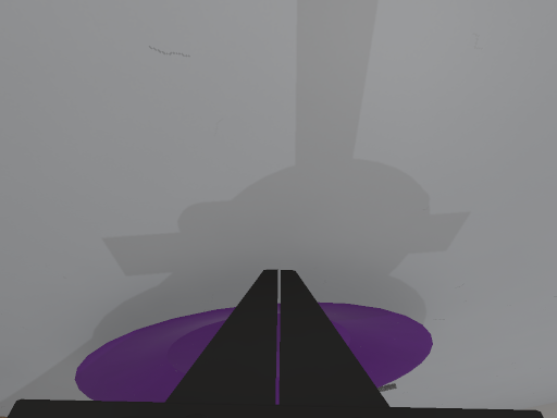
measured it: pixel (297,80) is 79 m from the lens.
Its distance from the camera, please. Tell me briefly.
About 79mm, going by the photo. Is 79 m a typo?
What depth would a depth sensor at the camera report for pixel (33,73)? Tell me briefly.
Roughly 72mm.
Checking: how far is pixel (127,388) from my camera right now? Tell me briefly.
Close to 197mm.
